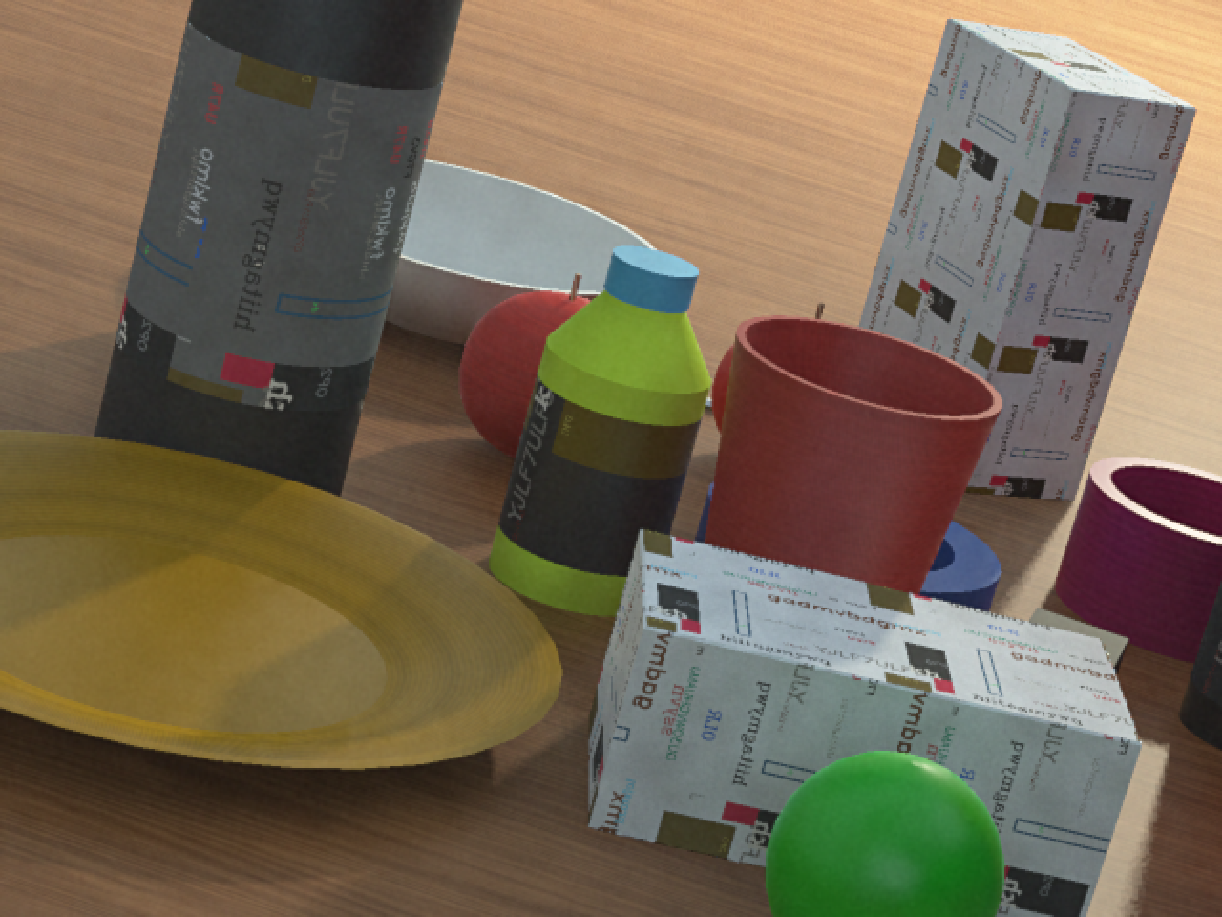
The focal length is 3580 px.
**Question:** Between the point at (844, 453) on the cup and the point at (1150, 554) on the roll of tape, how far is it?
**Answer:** 23 cm.

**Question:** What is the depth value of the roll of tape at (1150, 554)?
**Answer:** 133.6 cm.

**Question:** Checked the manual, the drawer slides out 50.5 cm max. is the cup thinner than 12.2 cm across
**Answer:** Yes.

